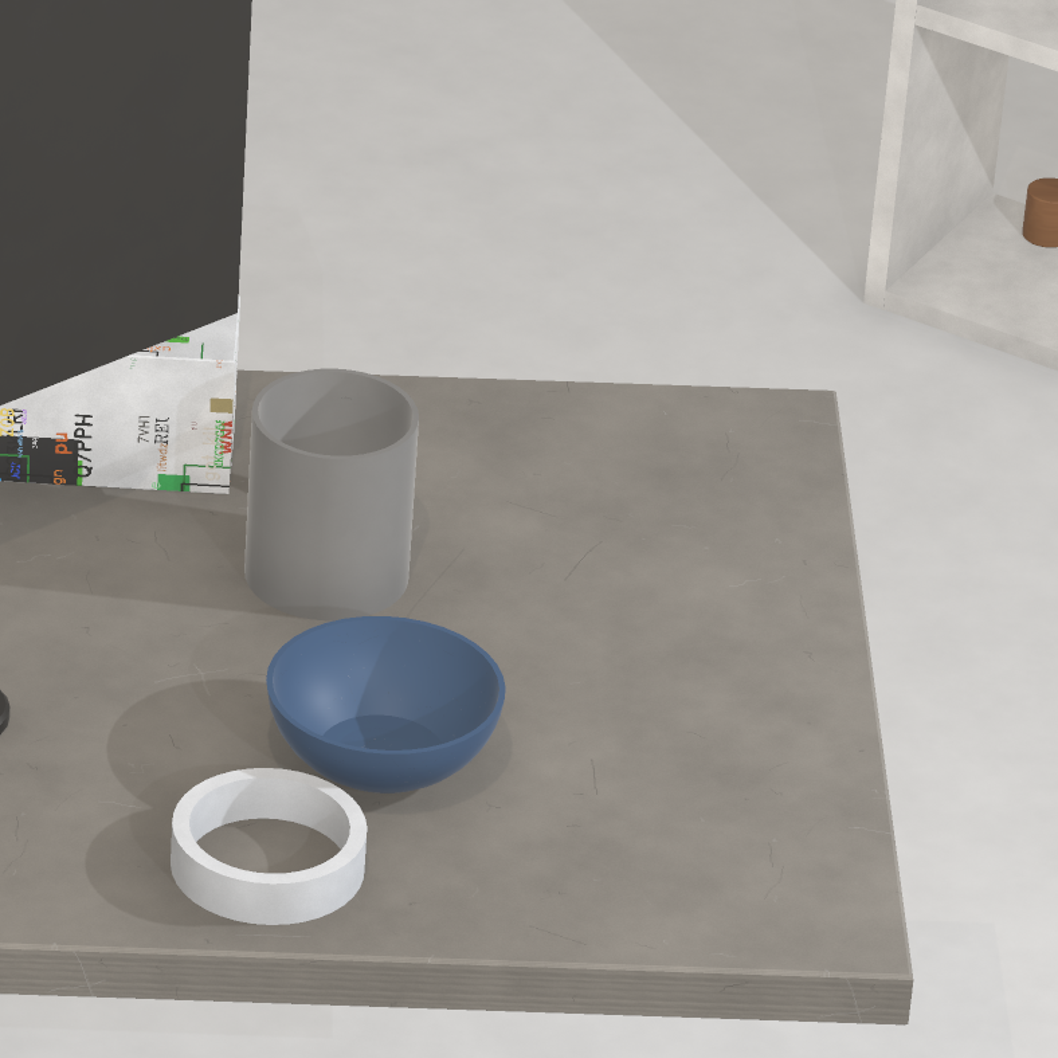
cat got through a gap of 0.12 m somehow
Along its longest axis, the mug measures 0.13 m.
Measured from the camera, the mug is 3.28 m away.
